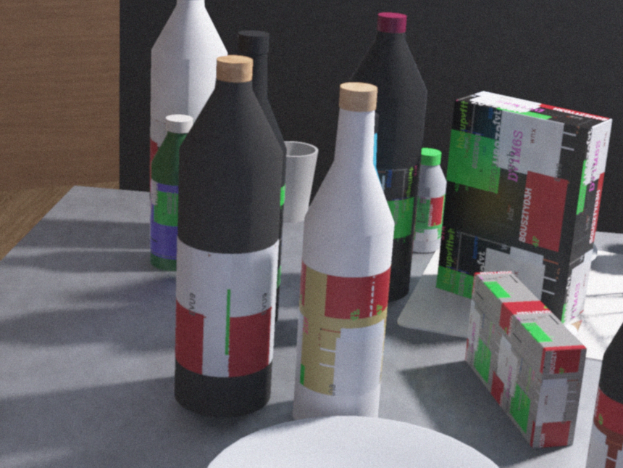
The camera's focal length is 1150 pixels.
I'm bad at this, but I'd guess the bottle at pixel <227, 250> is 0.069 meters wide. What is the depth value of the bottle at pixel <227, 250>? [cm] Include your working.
Real span ≈ 8.6 cm
Endpoints: (177, 235), (278, 237)
Span in the image = sqrt((278 - 177)^2 + (237 - 235)^2) = 101 px
Depth = focal length * real span / span in the image = 1150 * 8.6 / 101 = 97.9 cm
